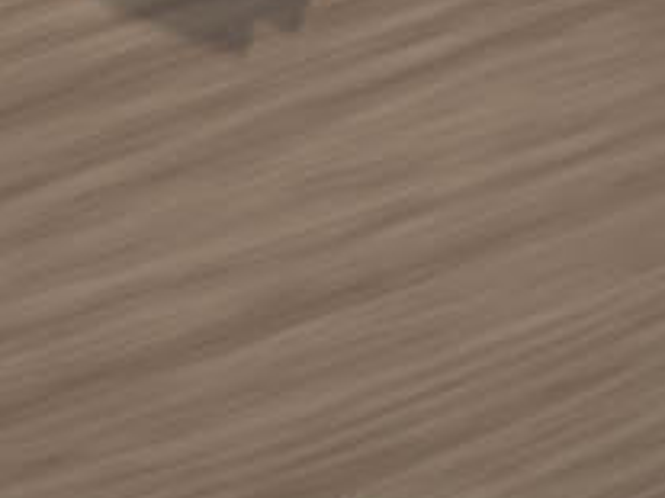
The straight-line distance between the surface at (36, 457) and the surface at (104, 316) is 28 mm.
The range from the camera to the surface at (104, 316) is 132 mm.
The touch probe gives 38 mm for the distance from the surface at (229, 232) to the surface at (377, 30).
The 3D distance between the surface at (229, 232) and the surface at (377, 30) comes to 38 mm.
